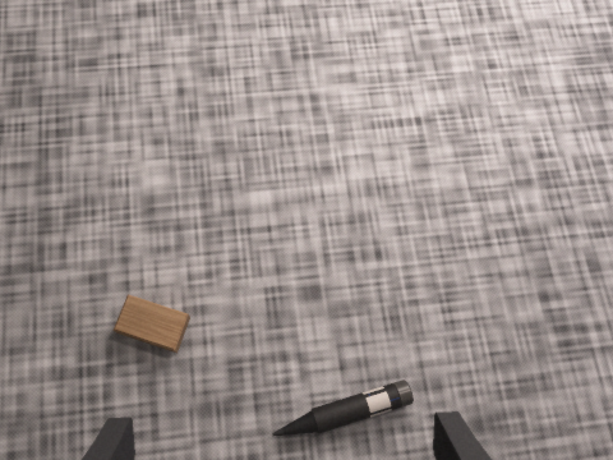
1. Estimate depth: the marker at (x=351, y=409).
around 40.8 cm
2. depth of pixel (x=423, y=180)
around 48.8 cm
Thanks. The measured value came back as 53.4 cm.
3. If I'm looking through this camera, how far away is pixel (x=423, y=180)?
53.4 cm
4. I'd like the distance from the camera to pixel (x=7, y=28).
around 54.4 cm
